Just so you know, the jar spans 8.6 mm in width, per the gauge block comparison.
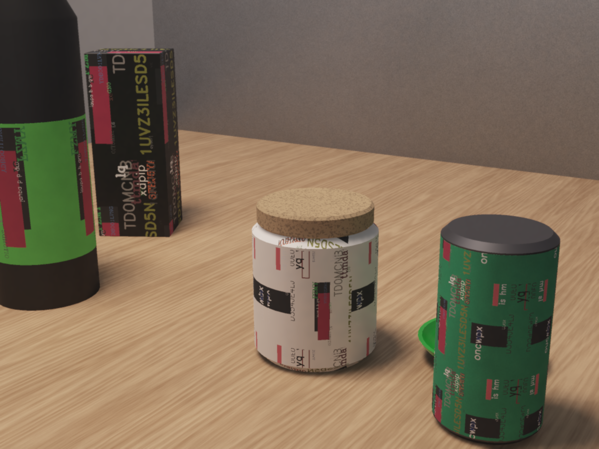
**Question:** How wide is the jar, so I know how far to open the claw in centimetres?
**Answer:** I think there's been a mix-up: it looks like 8.6 cm, not 8.6 mm.

